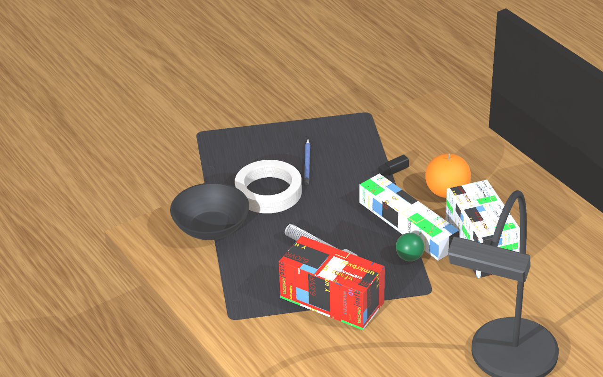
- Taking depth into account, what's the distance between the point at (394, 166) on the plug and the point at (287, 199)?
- 0.6 feet
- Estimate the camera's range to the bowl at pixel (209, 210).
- 7.1 feet
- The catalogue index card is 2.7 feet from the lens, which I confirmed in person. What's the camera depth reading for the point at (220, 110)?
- 13.1 feet
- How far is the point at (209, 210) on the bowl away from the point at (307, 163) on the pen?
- 0.6 feet
